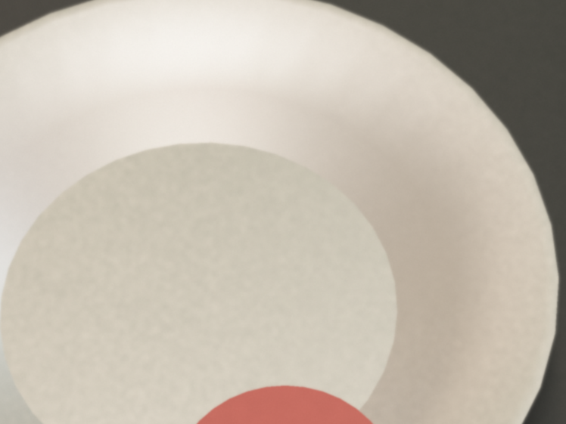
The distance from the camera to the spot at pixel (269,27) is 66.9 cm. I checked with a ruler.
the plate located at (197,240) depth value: 64.5 cm
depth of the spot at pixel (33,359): 62.1 cm
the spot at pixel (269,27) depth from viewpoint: 66.9 cm
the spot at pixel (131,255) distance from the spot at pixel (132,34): 8 cm
